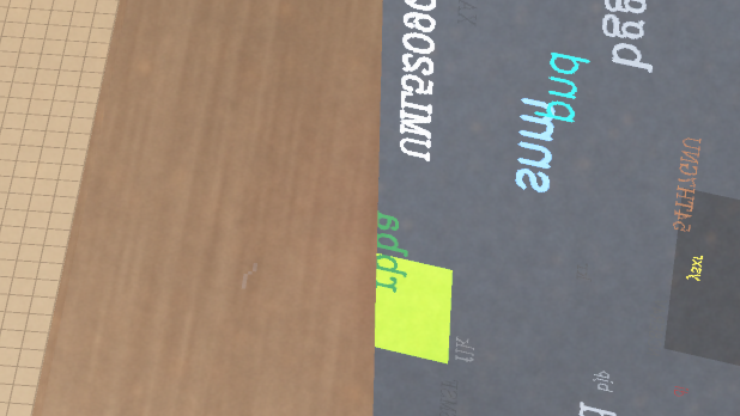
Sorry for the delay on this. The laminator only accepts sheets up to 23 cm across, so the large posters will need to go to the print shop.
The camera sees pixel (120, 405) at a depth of 57 cm.
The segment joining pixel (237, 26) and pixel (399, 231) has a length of 24 cm.
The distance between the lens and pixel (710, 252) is 39 cm.
